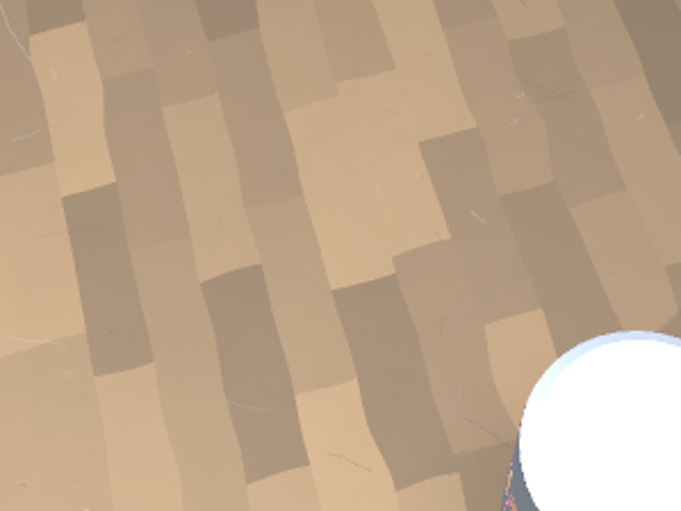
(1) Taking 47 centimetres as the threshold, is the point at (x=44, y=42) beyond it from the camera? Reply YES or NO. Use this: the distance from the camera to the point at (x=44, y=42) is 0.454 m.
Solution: NO
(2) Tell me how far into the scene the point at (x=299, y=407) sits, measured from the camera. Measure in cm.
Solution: Roughly 37.8 centimetres
